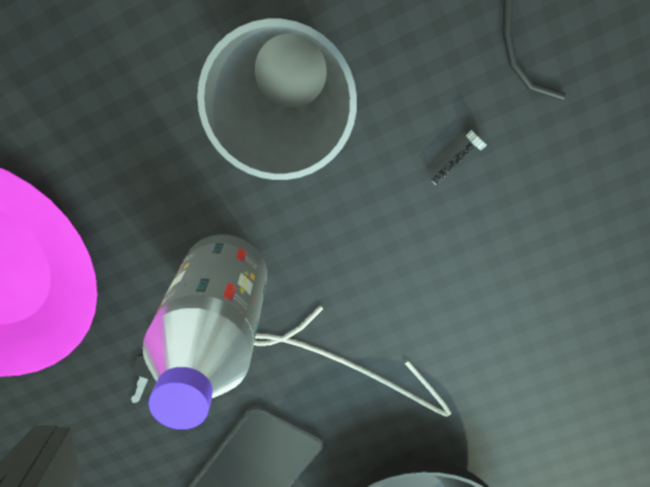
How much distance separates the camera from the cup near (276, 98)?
The distance between the lens and the cup near (276, 98) is 36.2 cm.
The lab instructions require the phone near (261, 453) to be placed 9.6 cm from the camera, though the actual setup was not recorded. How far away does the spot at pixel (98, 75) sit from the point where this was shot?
The z-distance from the camera to the spot at pixel (98, 75) is 36 cm.
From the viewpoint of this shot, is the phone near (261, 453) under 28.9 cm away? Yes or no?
no
